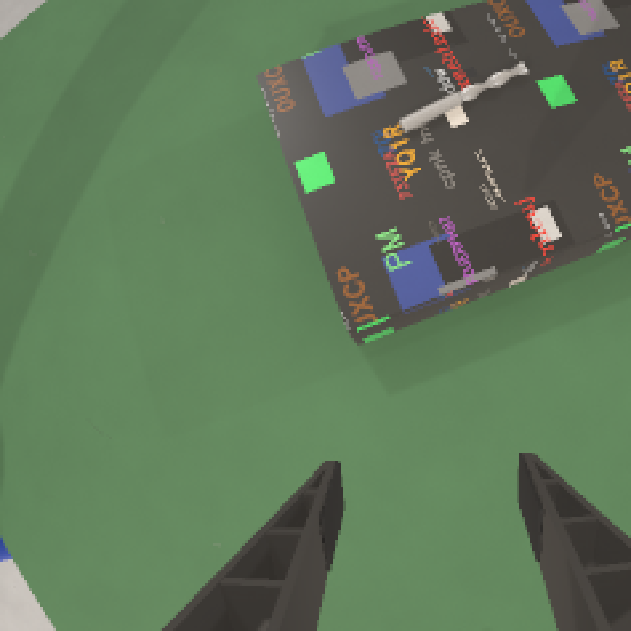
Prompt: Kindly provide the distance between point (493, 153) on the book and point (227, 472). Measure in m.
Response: 0.174

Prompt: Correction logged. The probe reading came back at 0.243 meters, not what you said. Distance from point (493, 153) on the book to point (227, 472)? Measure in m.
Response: 0.243

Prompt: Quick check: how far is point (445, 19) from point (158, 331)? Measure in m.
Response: 0.271

